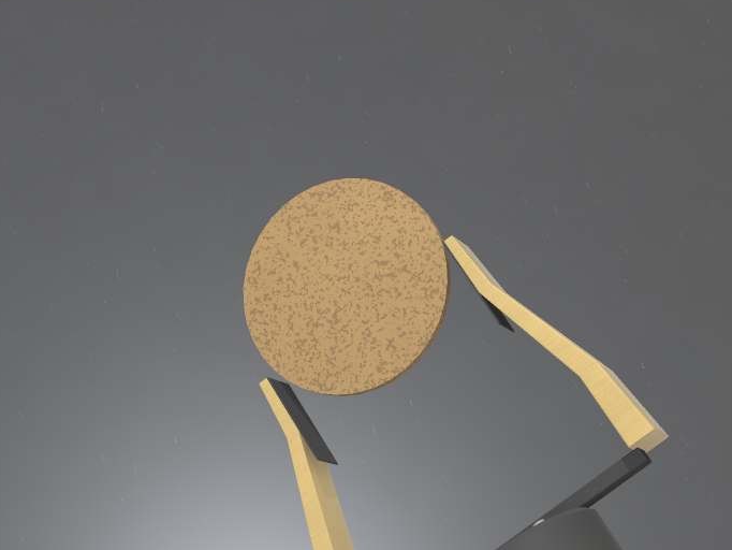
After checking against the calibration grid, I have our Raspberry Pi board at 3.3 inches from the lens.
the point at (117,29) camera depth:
72.2 inches
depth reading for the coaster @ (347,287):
27.2 inches
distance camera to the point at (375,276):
27 inches
